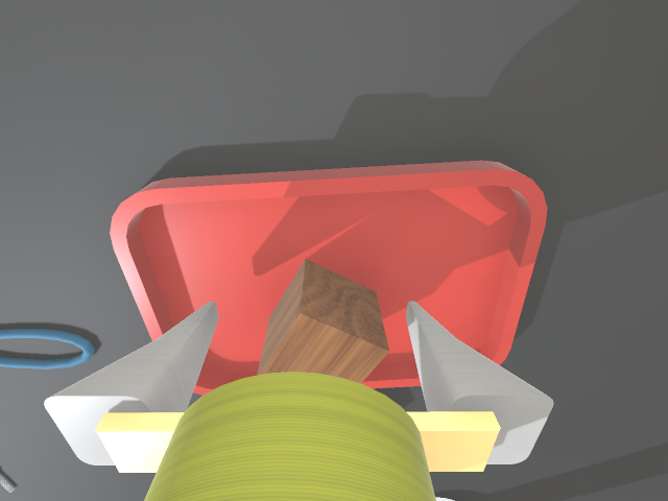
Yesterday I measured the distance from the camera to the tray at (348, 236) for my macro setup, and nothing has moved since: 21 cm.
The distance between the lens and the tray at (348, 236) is 21 cm.
